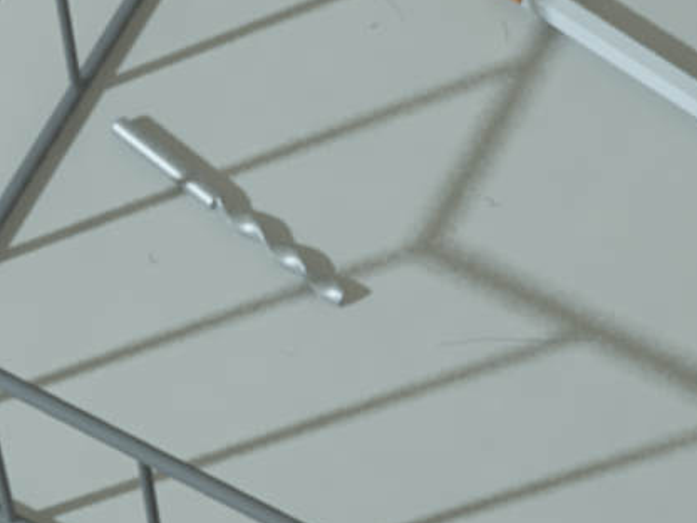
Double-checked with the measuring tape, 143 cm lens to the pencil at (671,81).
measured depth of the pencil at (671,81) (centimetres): 143
